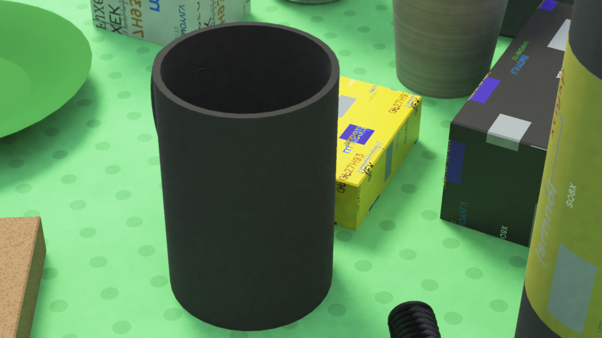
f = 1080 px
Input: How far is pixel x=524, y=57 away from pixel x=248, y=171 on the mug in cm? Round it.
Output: I'd say 19 cm.
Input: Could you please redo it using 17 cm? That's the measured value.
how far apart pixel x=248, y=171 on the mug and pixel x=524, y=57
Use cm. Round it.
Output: I get 17 cm.
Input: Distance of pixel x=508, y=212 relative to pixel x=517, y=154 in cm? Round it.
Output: Straight line: 3 cm.
